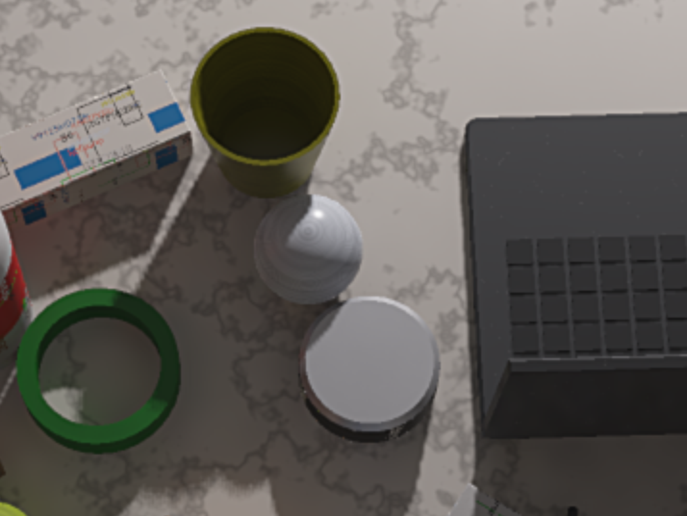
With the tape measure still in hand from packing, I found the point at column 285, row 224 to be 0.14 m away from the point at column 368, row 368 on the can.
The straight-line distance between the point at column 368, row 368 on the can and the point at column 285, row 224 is 0.14 m.
